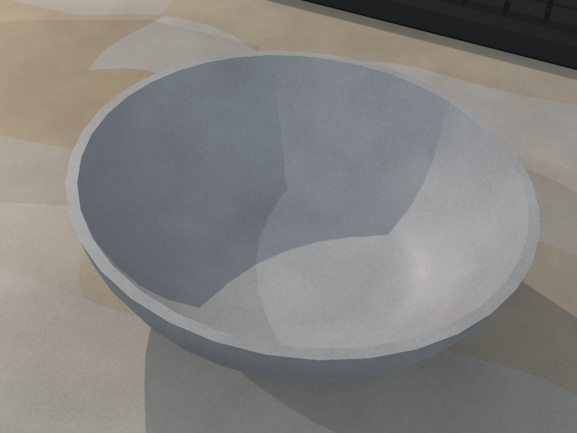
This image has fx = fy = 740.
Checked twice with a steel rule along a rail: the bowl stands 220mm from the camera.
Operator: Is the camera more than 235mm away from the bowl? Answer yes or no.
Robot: no
